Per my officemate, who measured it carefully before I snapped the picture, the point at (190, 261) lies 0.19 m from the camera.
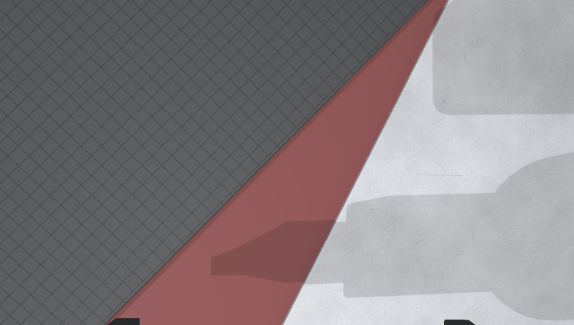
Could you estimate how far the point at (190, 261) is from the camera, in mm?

190 millimeters

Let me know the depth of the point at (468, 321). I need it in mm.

About 130 millimeters

